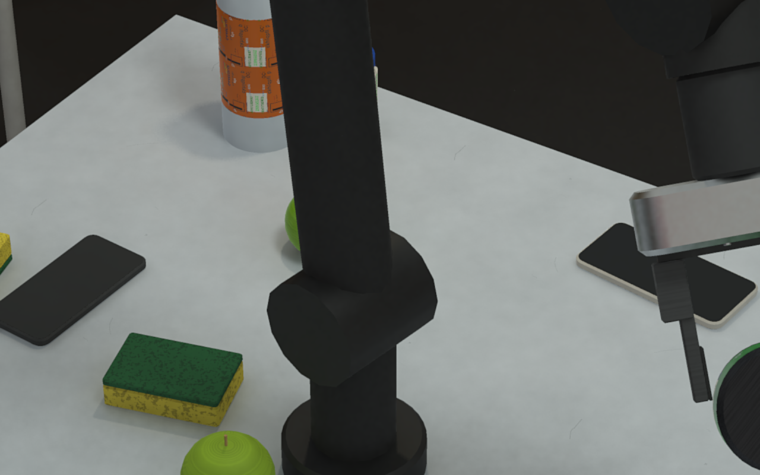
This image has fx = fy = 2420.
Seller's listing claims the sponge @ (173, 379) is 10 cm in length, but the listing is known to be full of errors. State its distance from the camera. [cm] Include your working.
Real span ≈ 10.8 cm
Edge pixels: (110, 366), (236, 392)
Span in the image = √((236 − 110)² + (392 − 366)²) = 129 px
Depth = focal length × real span / span in the image = 2420 × 10.8 / 129 = 202.6 cm
